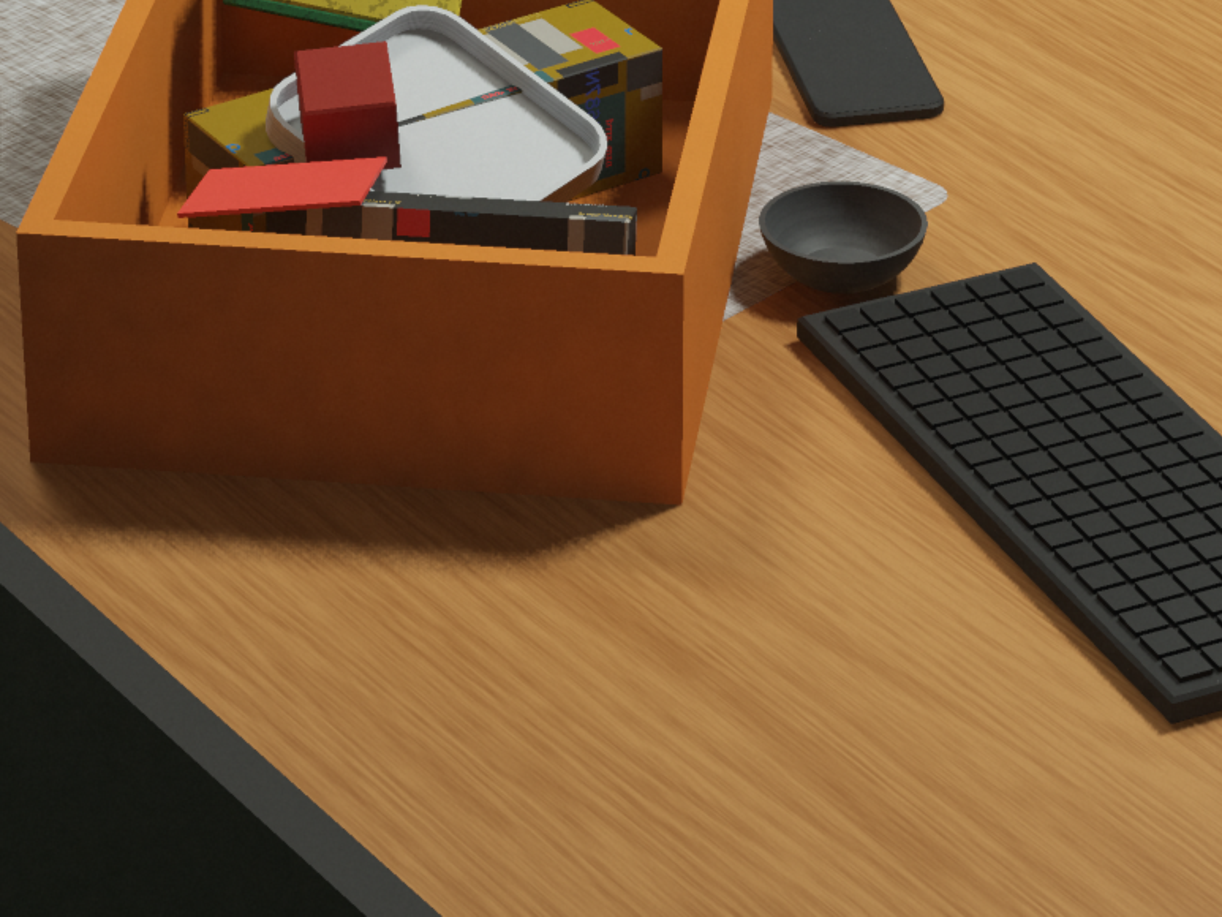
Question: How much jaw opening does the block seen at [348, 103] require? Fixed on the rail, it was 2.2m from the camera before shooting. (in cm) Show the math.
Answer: Depth = 220.0 cm, as given
Edge pixels: (299, 115), (395, 104)
Size in the image = √((395 - 299)² + (115 - 104)²) = 97 px
Focal length ≈ 5260 px
Actual size = depth · size in the image / focal length = 220.0 · 97 / 5260 = 4.1 cm
